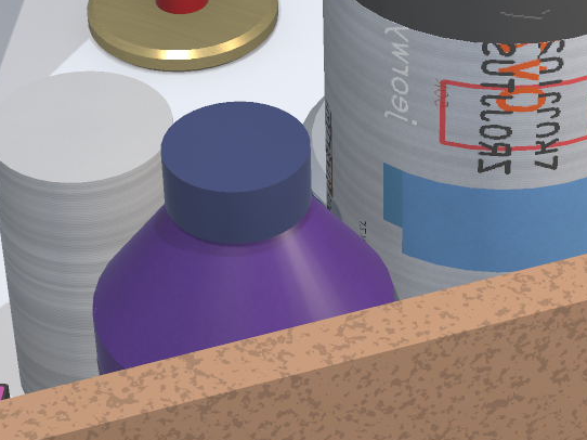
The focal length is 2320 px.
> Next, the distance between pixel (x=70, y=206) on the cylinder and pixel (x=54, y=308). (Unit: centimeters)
Around 3.4 cm.
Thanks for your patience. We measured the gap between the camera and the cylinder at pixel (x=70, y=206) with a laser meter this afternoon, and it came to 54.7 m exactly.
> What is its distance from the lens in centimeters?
That 54.7 m doesn't fit this picture. I'd estimate 54.7 cm.
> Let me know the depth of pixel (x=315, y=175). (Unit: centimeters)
Looks like 61.8 cm.
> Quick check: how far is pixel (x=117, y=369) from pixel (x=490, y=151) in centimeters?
My estimate is 8.8 cm.
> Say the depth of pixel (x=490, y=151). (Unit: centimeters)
Its depth is about 47.6 cm.
